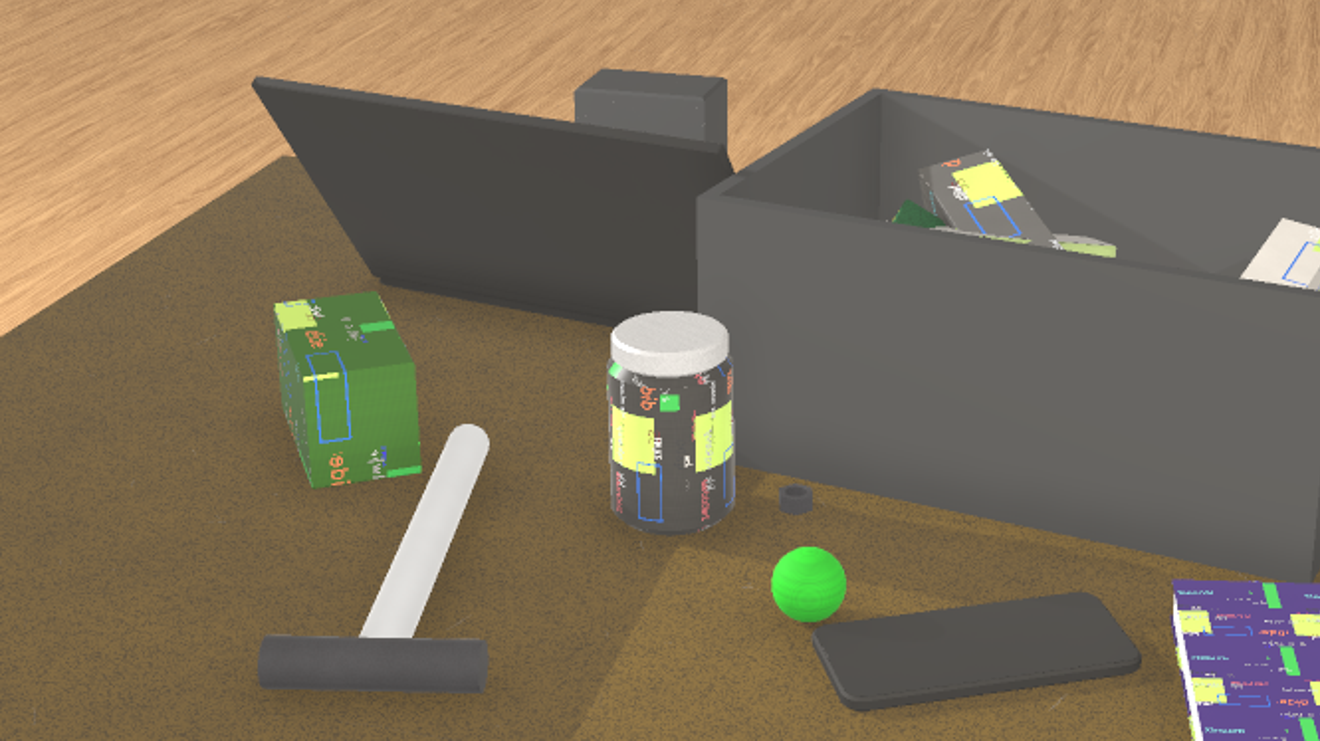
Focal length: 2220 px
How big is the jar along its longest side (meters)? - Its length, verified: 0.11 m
0.11 m
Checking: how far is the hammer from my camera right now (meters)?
0.99 m
